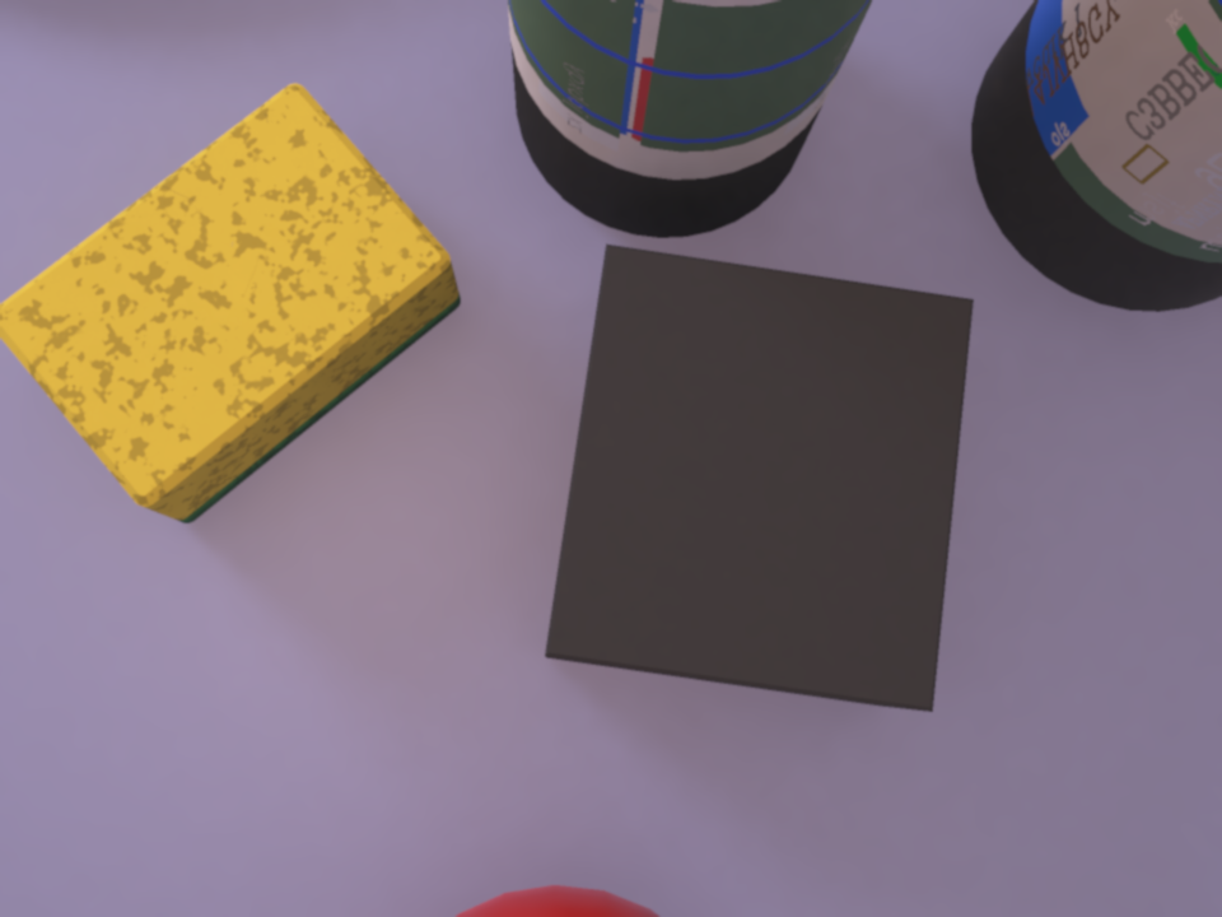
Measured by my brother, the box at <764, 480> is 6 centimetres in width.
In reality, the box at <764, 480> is 6 centimetres wide.
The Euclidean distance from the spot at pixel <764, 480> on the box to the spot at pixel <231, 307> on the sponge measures 9.1 centimetres.
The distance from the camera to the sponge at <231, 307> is 21.2 centimetres.
